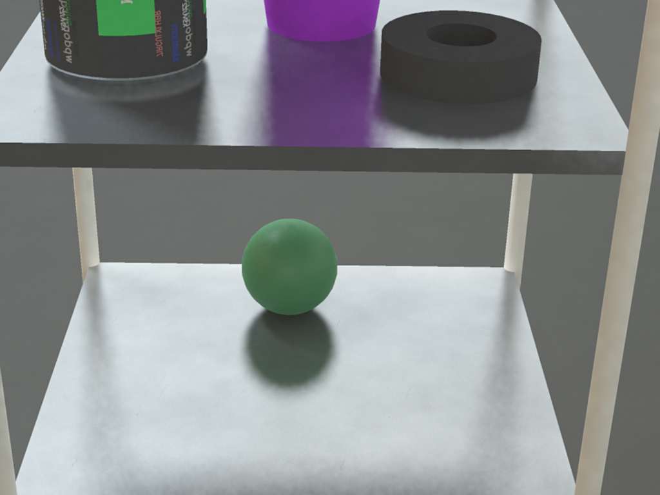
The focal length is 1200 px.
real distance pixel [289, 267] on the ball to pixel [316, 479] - 0.142m
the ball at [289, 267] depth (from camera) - 0.681m
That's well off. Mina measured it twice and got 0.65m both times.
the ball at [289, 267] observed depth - 0.65m
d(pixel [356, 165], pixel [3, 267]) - 0.718m
